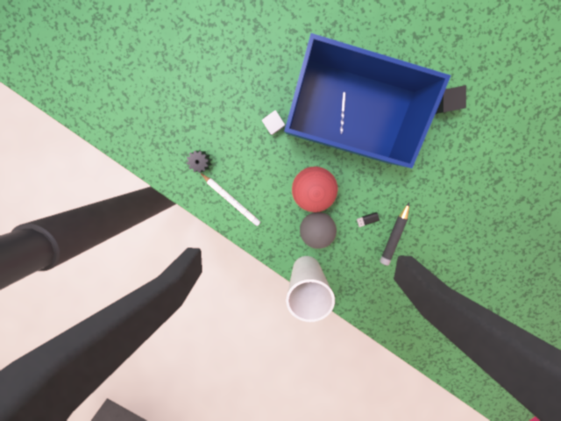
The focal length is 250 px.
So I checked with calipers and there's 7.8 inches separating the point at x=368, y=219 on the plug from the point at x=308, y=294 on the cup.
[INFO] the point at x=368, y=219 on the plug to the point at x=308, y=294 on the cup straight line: 7.8 inches
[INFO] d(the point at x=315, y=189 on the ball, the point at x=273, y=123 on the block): 5.7 inches
